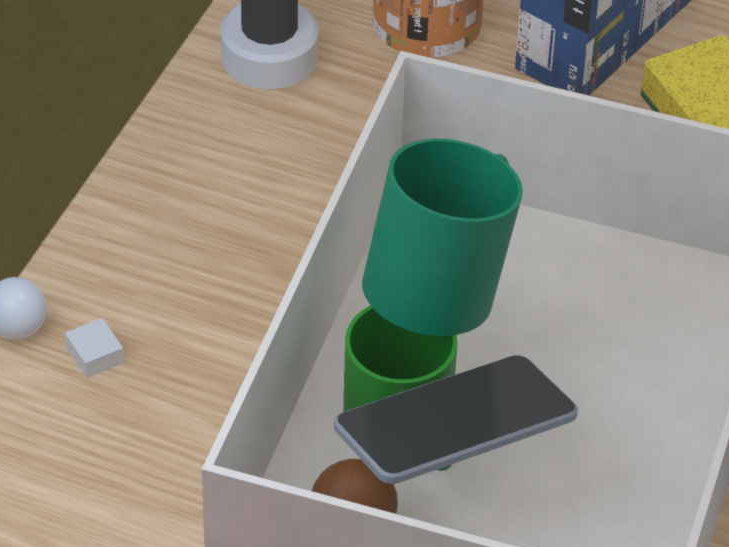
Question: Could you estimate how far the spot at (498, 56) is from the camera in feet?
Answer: about 6.9 feet

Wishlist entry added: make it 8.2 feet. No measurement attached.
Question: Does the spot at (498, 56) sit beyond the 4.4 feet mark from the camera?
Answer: yes

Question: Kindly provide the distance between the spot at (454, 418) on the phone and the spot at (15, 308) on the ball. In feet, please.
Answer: about 1.1 feet

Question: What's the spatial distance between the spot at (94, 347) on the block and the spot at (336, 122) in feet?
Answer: about 1 foot

